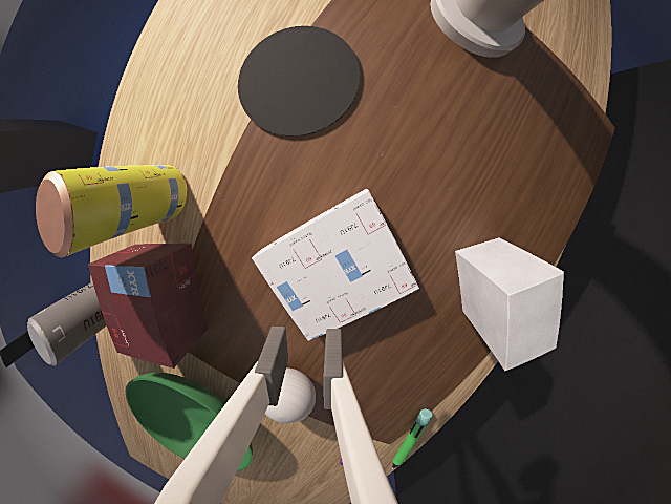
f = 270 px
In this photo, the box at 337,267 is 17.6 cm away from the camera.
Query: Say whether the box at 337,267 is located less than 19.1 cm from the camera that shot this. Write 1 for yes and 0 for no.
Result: 1
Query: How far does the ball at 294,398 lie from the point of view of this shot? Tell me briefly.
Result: The ball at 294,398 sits 18.9 cm from the camera.
